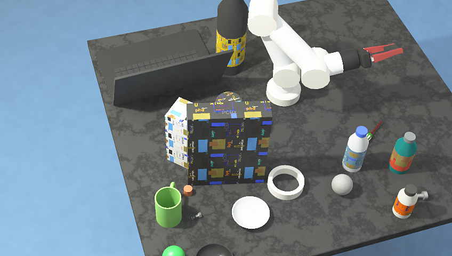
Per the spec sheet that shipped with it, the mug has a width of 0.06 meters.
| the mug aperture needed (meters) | 0.06 |
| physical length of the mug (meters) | 0.1 |
